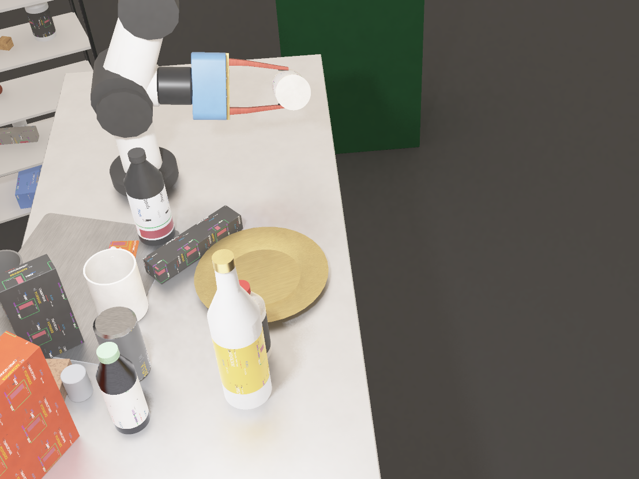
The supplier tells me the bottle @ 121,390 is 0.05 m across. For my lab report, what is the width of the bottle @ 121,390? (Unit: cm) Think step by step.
Physical size = 5.0 cm, as given
So the width is 5.0 cm.
